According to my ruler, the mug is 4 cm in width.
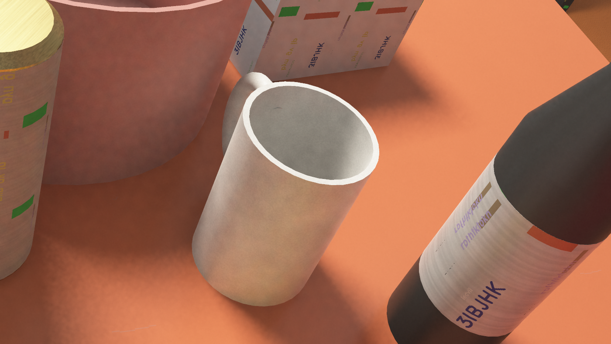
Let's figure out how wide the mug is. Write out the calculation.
Actual size ≈ 4.0 cm (given)
No estimate is needed, so the answer is 4.0 cm.
